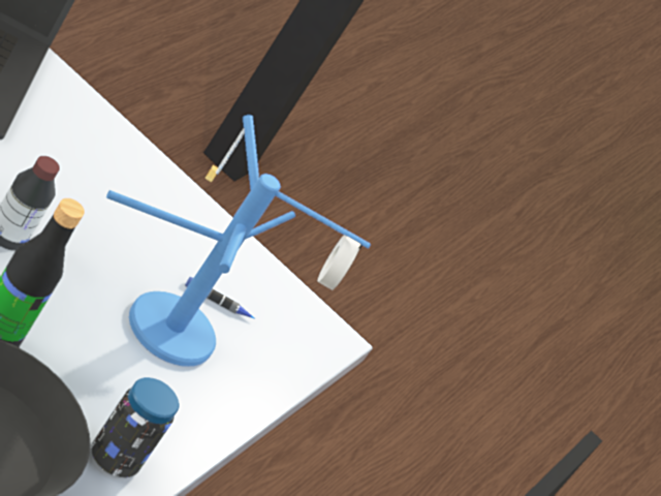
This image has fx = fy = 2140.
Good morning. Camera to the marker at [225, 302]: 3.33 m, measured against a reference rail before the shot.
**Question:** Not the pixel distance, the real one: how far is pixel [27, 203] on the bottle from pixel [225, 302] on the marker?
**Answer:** 0.38 m

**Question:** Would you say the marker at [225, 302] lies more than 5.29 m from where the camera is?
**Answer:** no

